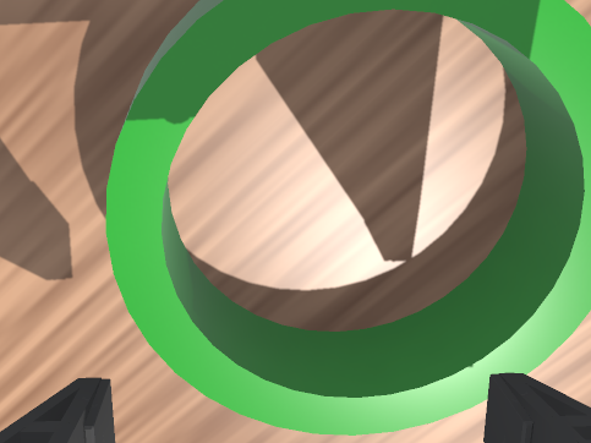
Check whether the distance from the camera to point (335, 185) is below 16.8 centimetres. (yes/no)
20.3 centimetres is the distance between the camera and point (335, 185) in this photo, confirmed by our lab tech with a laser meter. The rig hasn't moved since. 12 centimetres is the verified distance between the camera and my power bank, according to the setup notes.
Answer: No.
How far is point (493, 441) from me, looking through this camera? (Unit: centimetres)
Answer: 17.3
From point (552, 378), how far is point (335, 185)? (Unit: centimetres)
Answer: 10.7
